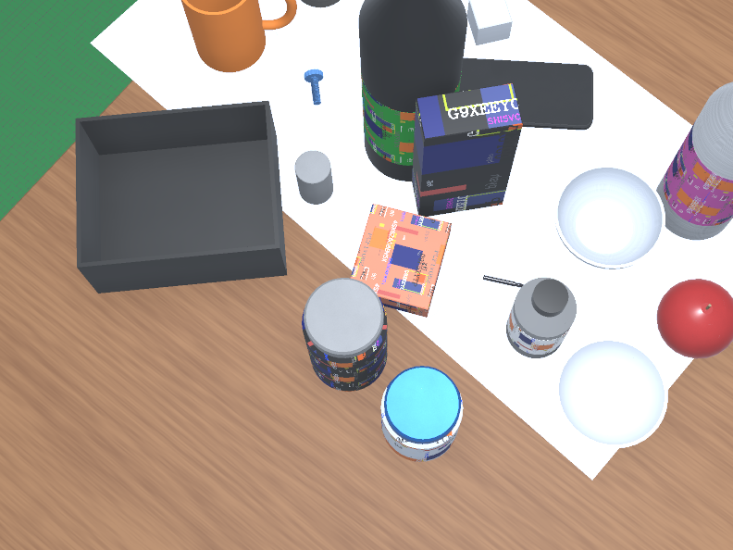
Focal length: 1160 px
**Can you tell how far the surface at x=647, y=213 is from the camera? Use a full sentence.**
The surface at x=647, y=213 has a depth from the camera of 43.5 inches.

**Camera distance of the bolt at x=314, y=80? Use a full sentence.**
In camera coordinates, the bolt at x=314, y=80 has a depth of 45.5 inches.

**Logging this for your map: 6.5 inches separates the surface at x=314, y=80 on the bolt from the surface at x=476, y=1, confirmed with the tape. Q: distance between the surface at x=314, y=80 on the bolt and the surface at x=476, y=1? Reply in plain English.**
Straight-line distance, the surface at x=314, y=80 on the bolt to the surface at x=476, y=1: 6.5 inches.

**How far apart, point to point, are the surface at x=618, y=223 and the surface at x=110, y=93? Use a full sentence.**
Measured in 3D, the distance from the surface at x=618, y=223 to the surface at x=110, y=93 is 42.4 inches.

